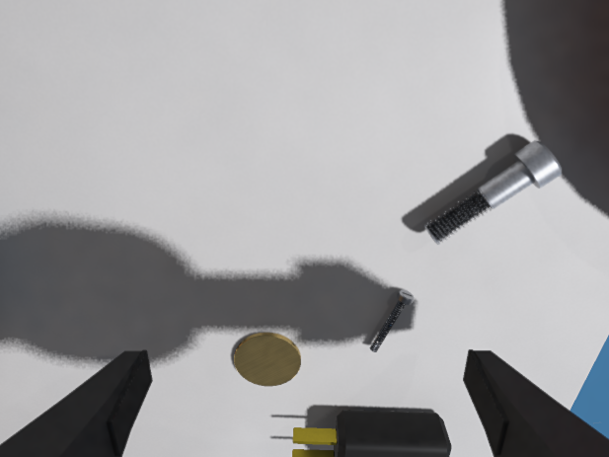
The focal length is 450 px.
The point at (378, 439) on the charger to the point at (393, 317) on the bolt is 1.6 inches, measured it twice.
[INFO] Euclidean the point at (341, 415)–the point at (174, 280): 2.8 inches
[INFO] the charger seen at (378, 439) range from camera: 5.4 inches
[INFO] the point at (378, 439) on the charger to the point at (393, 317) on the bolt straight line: 1.6 inches
